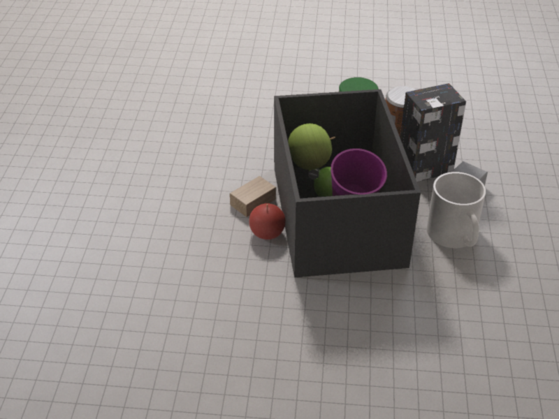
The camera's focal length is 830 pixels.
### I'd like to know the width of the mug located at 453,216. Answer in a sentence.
My estimate is 0.3 feet.

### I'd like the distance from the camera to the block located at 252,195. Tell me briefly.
Approximately 5 feet.

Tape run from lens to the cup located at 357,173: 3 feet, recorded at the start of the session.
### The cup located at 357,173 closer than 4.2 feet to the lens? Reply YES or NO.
YES

